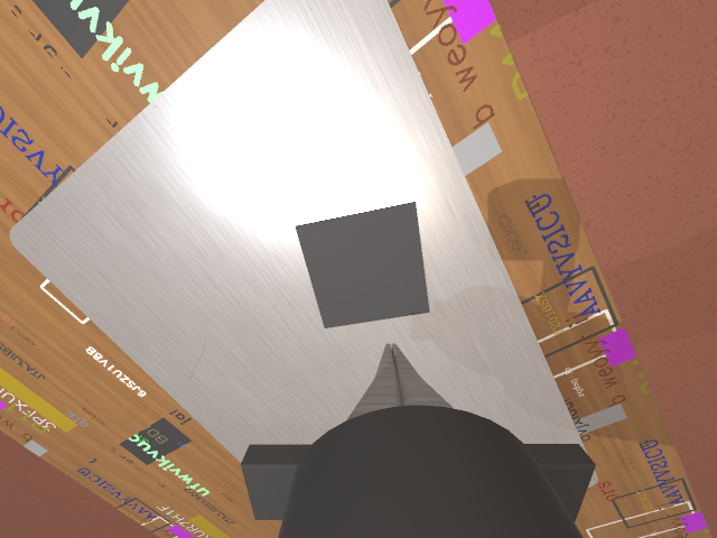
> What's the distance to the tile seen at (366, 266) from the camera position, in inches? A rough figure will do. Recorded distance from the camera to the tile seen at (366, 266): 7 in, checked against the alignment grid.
7 in
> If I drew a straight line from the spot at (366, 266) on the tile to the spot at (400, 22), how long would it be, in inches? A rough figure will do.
5 in
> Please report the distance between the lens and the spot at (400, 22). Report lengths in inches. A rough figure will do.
5 in
